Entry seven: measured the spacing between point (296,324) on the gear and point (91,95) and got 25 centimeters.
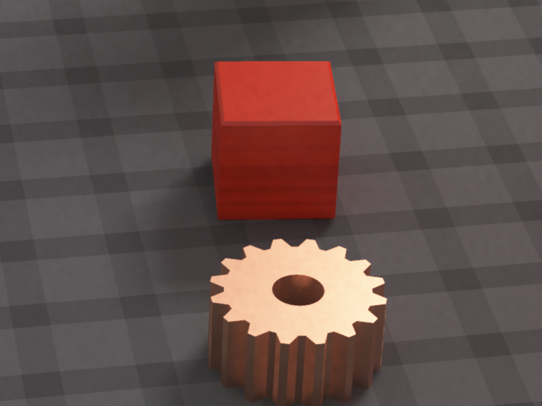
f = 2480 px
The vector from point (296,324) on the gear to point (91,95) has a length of 25 centimeters.
